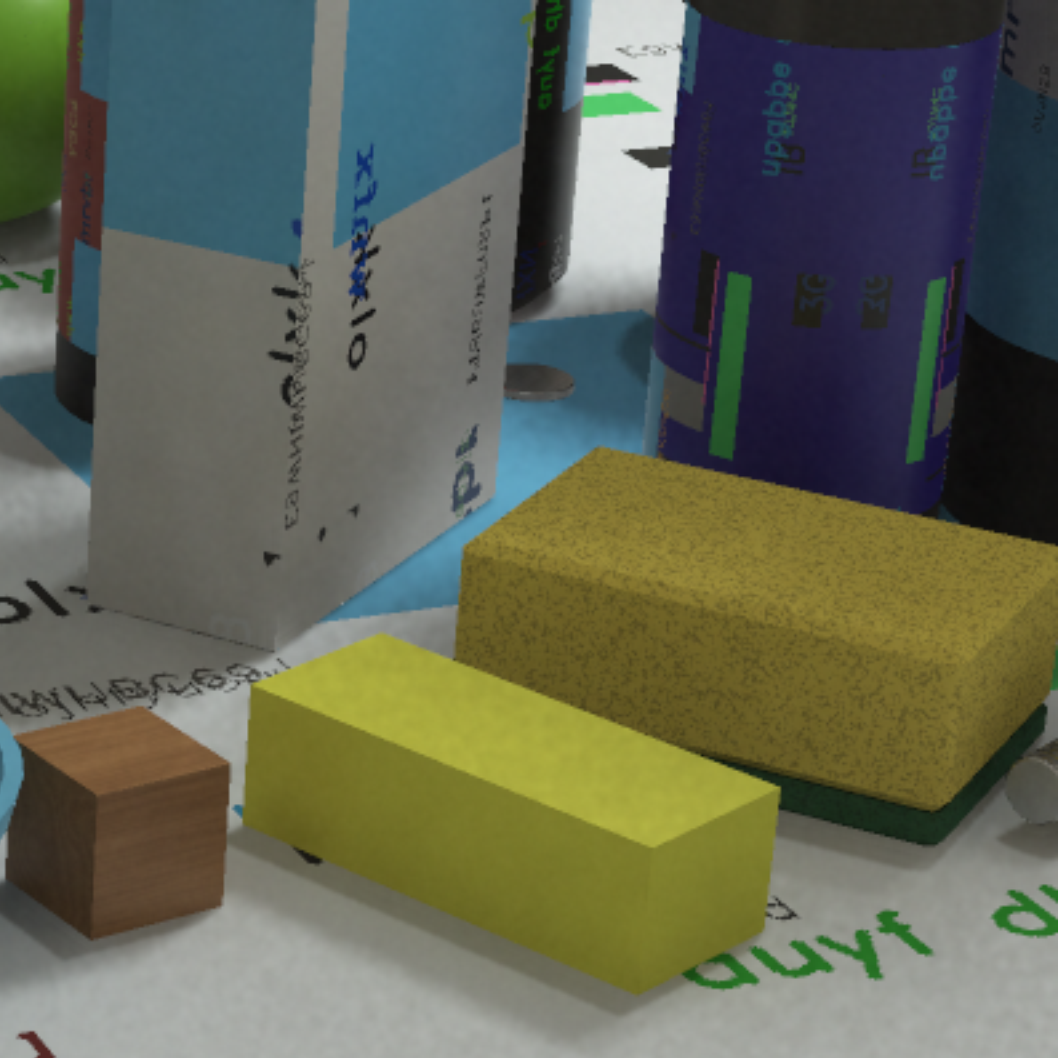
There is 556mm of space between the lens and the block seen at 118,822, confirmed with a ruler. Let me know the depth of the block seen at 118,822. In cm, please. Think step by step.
Distance ≈ 55.6 cm (given)
Answer: 55.6 cm
